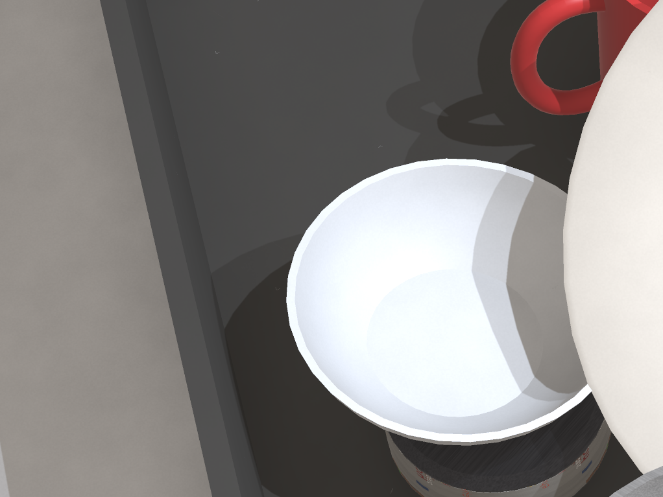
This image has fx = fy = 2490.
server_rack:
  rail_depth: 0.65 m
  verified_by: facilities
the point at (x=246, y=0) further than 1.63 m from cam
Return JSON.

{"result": false}

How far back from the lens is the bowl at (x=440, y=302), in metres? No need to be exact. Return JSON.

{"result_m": 0.92}

